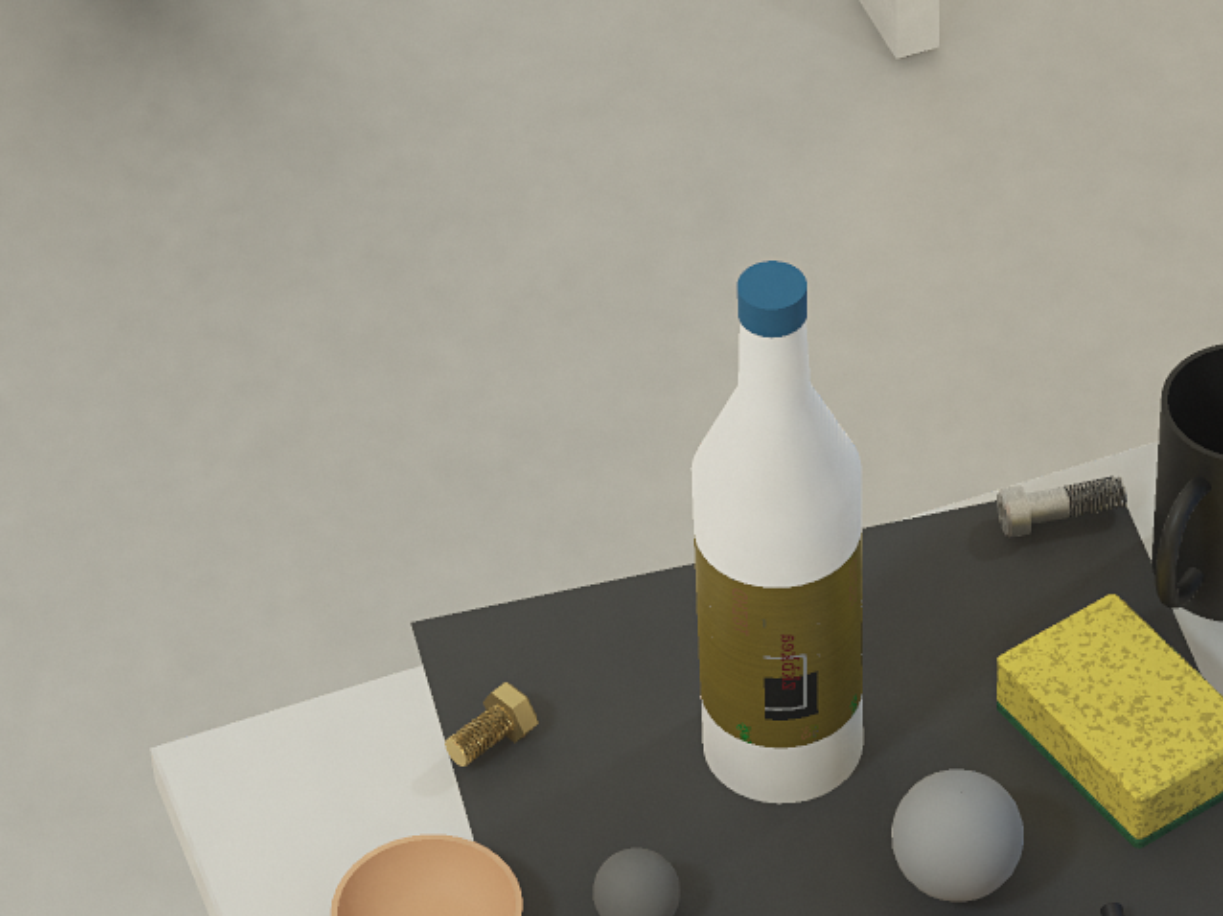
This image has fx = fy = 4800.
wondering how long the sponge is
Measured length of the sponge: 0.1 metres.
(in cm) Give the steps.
Physical size = 10.0 cm (from the question)
So the length is 10.0 cm.
